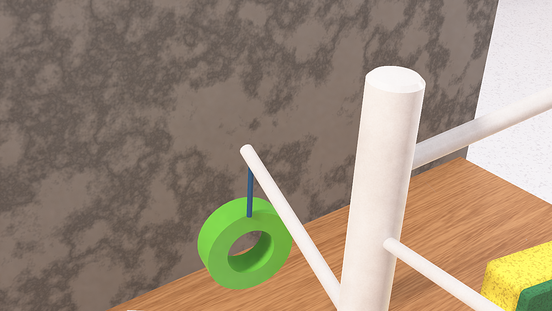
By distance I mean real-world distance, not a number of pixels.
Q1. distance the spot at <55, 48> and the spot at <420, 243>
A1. 15 inches

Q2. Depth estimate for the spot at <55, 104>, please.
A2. 18 inches

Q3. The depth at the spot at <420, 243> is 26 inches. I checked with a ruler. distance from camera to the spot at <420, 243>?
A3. 26 inches

